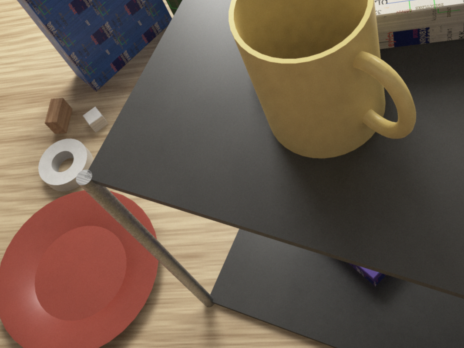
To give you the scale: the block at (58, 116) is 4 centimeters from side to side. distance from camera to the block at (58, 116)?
Along the camera's viewing axis, the block at (58, 116) is 111.1 centimeters out.

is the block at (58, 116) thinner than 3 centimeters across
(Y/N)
N

